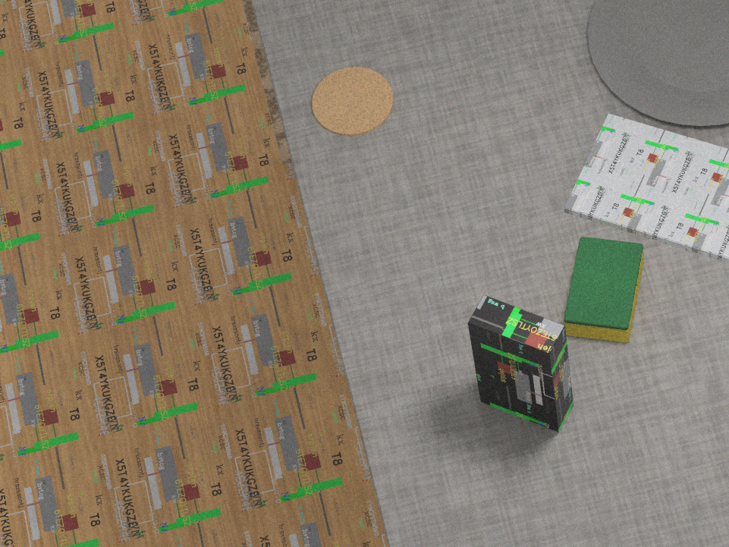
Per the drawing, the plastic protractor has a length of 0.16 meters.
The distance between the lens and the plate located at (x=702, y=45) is 3.42 meters.
